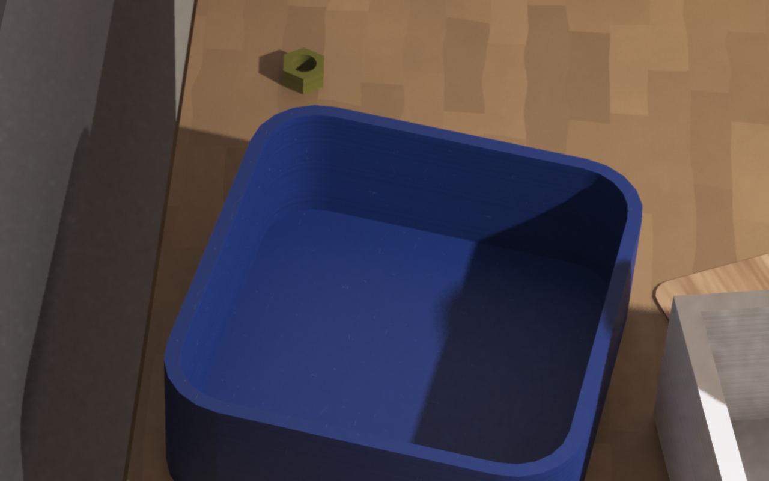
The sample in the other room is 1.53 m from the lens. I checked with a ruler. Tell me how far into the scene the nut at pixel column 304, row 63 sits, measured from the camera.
roughly 1.36 m
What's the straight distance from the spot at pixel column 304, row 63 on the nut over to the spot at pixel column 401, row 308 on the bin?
roughly 0.16 m
